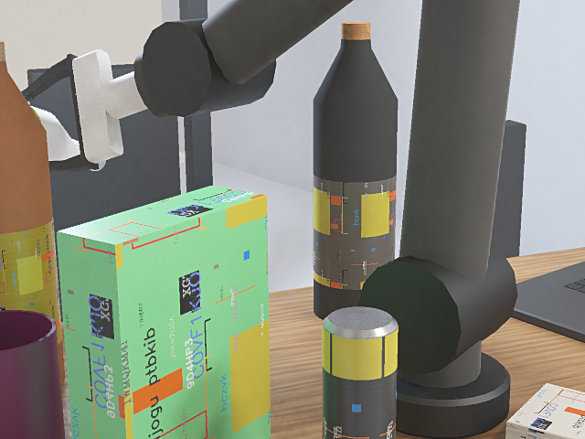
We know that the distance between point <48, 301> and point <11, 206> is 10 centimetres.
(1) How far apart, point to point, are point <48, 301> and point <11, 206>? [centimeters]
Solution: 10 centimetres.
